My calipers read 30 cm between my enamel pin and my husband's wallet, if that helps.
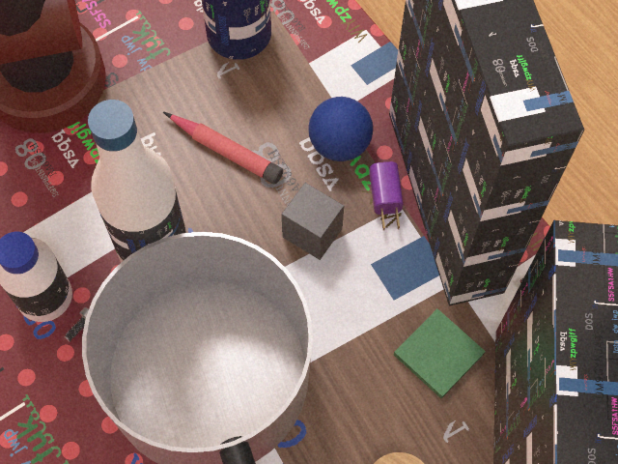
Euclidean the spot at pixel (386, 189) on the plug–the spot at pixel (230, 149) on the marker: 14.3 cm
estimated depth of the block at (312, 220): 87.2 cm
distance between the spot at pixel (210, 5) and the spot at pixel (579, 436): 49.8 cm
